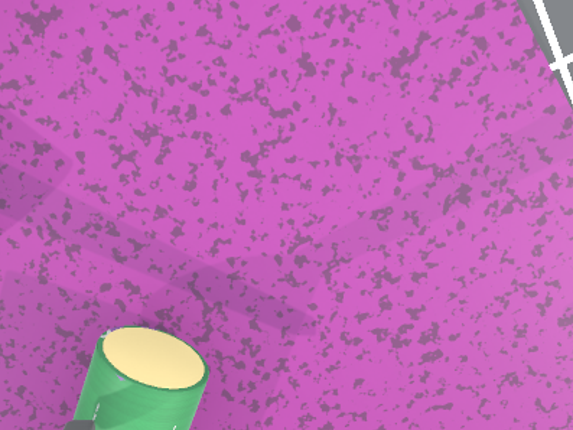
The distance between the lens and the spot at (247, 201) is 17cm.
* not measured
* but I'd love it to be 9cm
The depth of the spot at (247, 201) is 17cm.
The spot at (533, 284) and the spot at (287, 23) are 8cm apart.
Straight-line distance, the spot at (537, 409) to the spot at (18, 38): 15cm.
